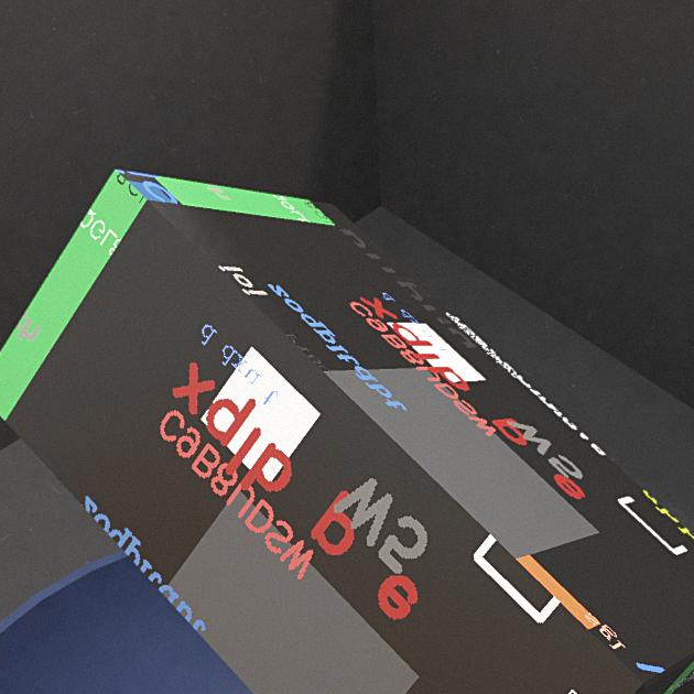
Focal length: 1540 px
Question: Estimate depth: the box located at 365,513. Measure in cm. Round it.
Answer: 31 cm

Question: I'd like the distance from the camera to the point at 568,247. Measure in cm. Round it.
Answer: 56 cm

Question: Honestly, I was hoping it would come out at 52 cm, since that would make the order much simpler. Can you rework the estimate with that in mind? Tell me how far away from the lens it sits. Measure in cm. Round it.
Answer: 56 cm

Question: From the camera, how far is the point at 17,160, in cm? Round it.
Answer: 49 cm

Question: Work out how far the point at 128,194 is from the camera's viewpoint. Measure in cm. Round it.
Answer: 34 cm

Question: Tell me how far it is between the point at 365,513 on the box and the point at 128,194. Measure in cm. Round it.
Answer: 9 cm

